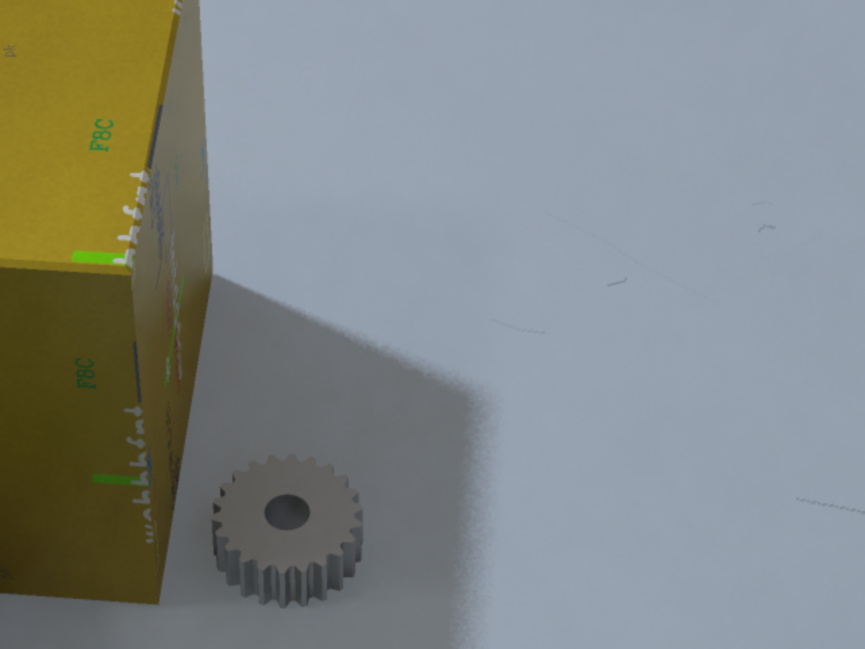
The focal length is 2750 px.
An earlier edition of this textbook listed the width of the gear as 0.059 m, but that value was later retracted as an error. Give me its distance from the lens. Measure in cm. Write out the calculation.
Real size ≈ 2.2 cm
Endpoints: (212, 535), (361, 526)
Size in the image = √((361 - 212)² + (535 - 526)²) = 149 px
Depth = focal length · real size / size in the image = 2750 · 2.2 / 149 = 40.6 cm
